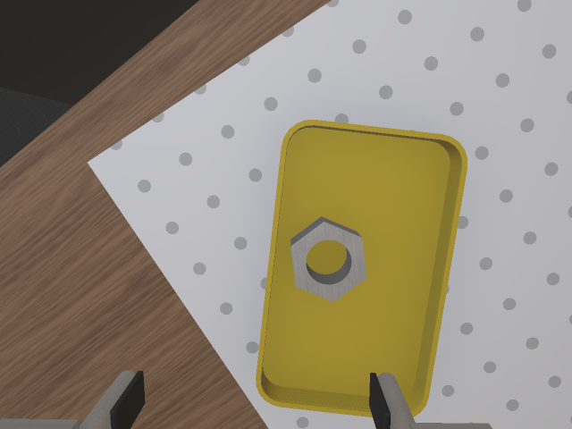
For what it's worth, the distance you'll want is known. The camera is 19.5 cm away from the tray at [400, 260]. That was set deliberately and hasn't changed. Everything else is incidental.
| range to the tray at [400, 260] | 19.5 cm |
